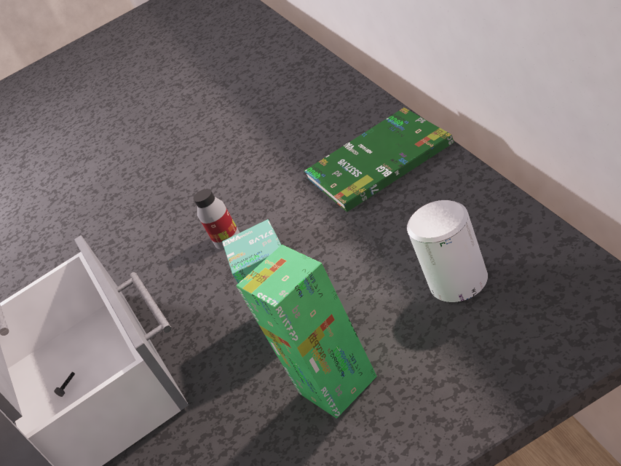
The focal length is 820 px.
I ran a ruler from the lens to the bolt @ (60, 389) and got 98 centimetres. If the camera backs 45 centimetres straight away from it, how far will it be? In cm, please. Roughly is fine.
It works out to 143 centimetres.
